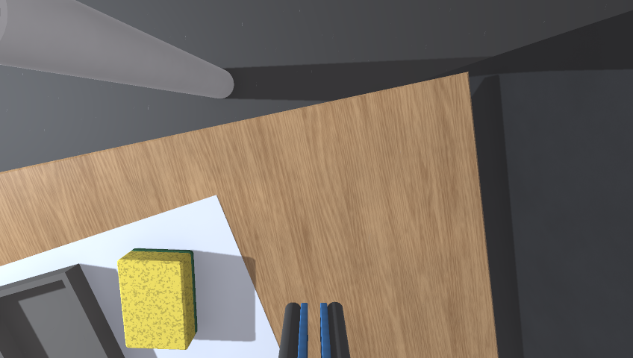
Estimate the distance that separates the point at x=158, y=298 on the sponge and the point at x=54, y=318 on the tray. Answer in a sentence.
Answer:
The straight-line distance between the point at x=158, y=298 on the sponge and the point at x=54, y=318 on the tray is 14.1 cm.
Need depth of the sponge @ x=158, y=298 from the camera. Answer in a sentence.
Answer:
The distance from the camera to the sponge @ x=158, y=298 is 30.8 cm.
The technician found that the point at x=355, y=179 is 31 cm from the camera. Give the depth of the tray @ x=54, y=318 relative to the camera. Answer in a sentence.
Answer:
Relative to the camera, the tray @ x=54, y=318 sits at a depth of 34.1 cm.
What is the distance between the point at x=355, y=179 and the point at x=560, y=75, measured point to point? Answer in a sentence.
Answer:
Taking depth into account, the point at x=355, y=179 and the point at x=560, y=75 are 17.8 cm apart.
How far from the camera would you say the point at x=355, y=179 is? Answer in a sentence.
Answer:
Relative to the camera, the point at x=355, y=179 sits at a depth of 31 cm.
